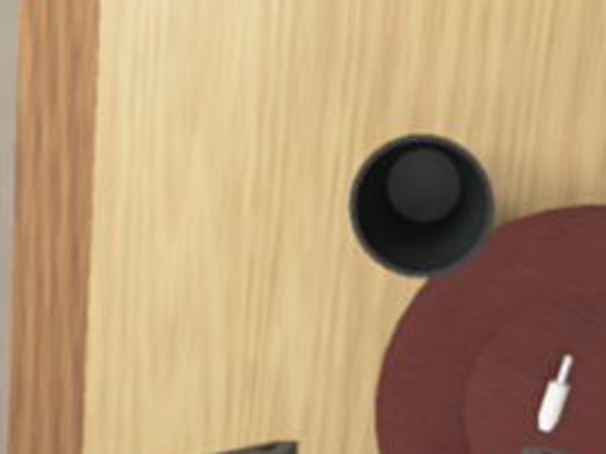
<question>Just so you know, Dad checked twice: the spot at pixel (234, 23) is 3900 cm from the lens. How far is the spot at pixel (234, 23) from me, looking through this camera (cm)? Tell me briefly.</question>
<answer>I think there's been a mix-up: it looks like 50.7 cm, not 3900 cm.</answer>
